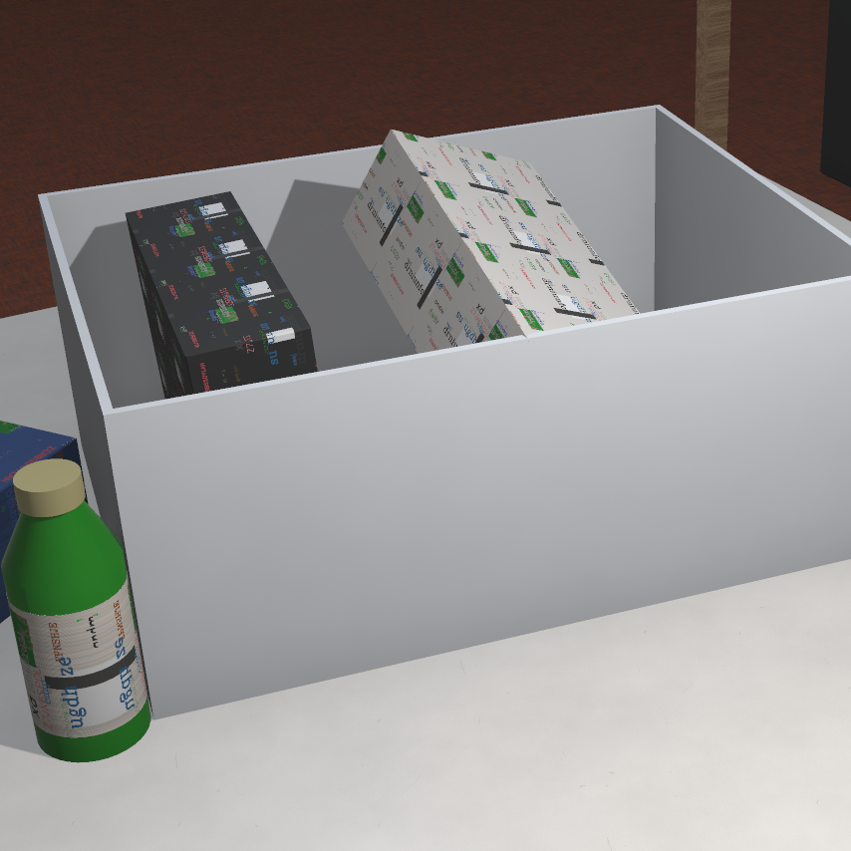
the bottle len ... 148 mm
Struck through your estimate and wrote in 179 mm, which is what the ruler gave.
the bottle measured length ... 179 mm
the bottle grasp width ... 66 mm
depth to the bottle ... 933 mm
